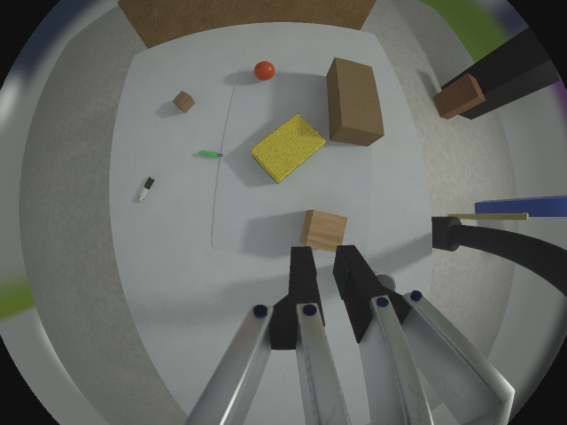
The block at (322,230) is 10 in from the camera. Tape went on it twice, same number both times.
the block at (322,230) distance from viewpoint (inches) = 10
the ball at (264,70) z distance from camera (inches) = 10.5
